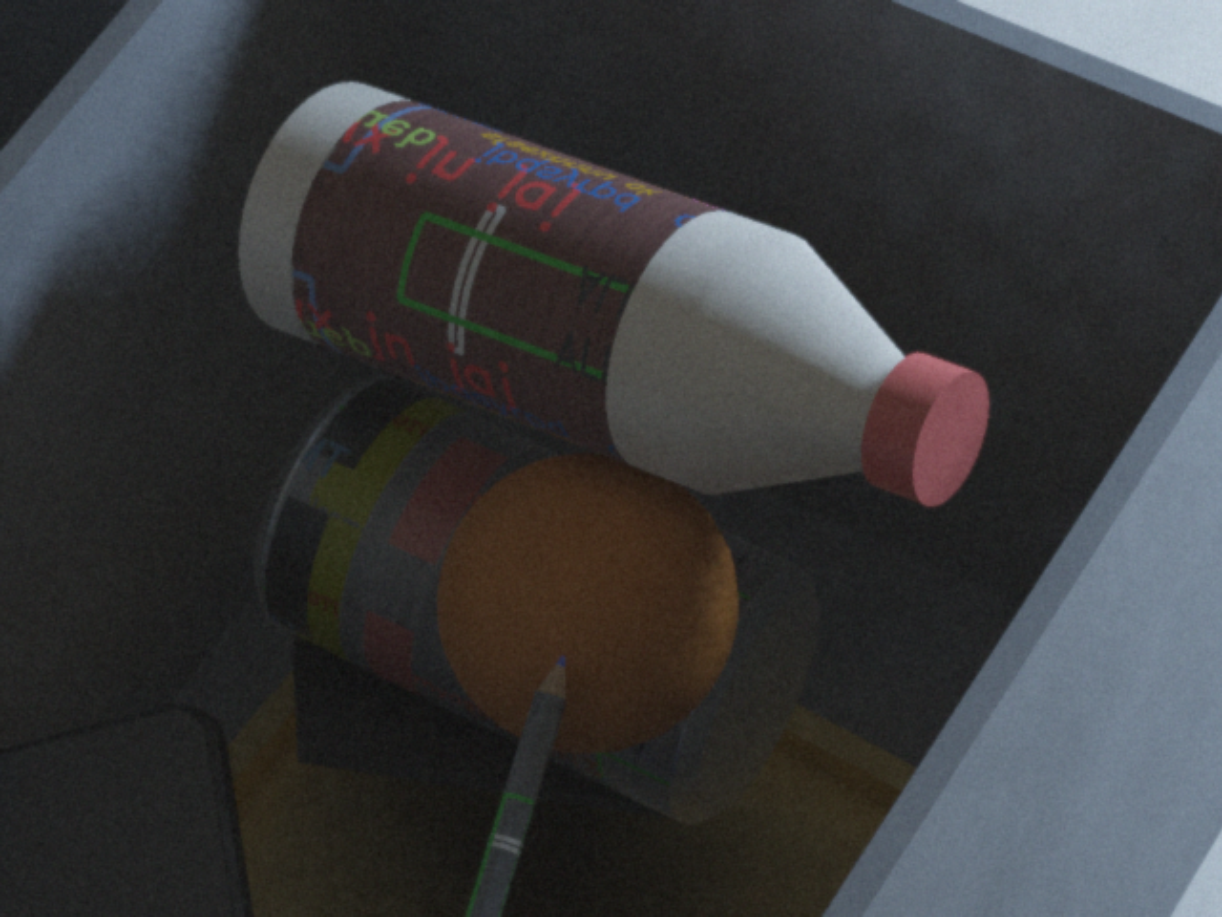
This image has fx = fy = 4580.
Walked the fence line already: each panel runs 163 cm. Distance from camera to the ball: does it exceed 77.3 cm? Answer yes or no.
Yes
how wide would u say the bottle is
Roughly 5.8 cm
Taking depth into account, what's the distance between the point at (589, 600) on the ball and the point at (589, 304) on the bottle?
Roughly 6.3 cm
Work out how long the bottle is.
Roughly 17.6 cm
